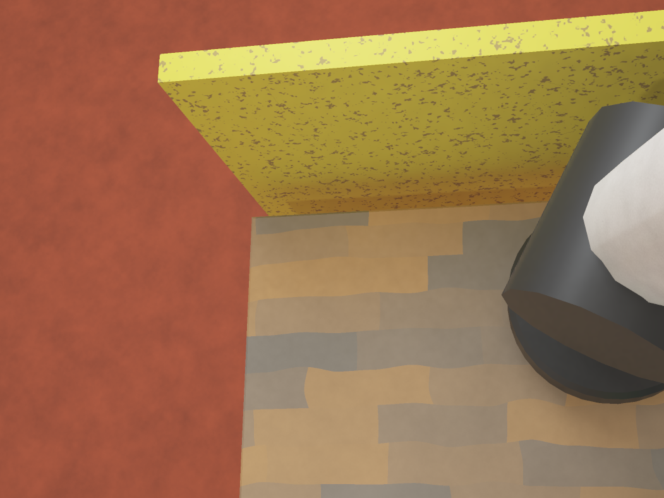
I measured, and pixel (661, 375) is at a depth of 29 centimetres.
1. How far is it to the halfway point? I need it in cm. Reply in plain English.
Going by the figure you gave, it's 14.5 centimetres.
